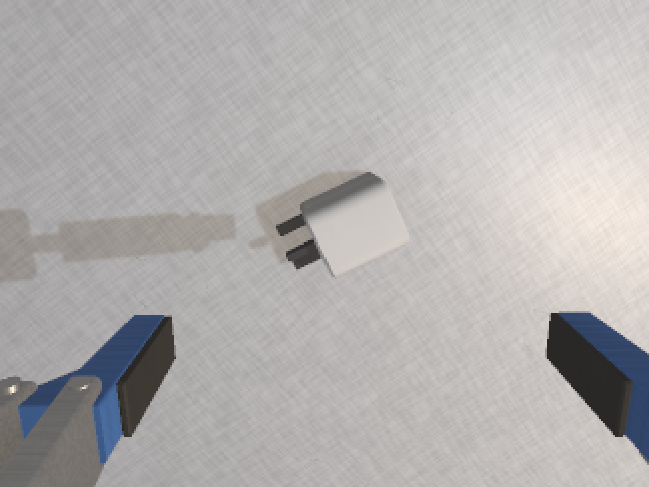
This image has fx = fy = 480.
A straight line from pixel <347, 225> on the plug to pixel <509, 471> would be 24 centimeters long.
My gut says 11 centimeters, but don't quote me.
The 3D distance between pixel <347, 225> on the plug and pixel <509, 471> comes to 24 centimeters.
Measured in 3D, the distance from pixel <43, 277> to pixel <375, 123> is 22 centimeters.
